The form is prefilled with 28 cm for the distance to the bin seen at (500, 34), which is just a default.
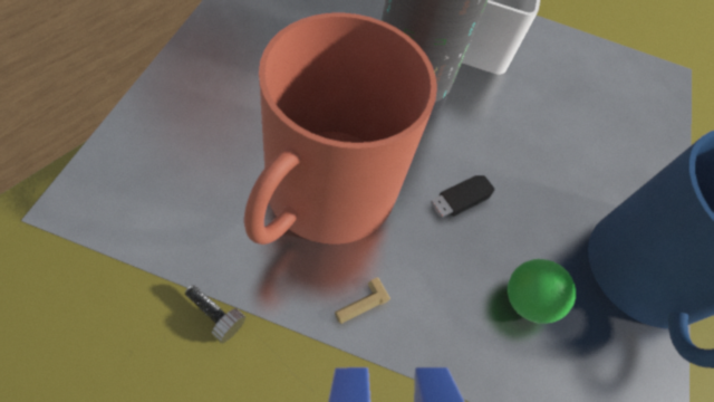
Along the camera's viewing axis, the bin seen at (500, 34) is 39 cm out.
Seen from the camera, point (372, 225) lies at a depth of 32 cm.
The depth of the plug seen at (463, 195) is 35 cm.
